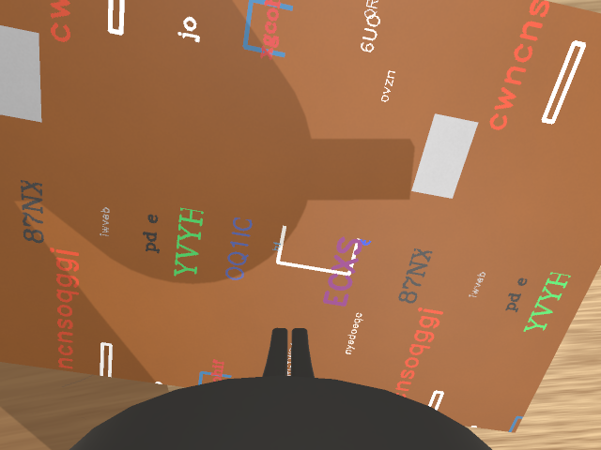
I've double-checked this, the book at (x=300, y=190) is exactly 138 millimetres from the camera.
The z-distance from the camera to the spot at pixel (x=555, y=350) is 164 millimetres.
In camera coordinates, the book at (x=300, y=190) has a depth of 138 millimetres.
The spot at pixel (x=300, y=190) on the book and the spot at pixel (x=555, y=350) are 121 millimetres apart.
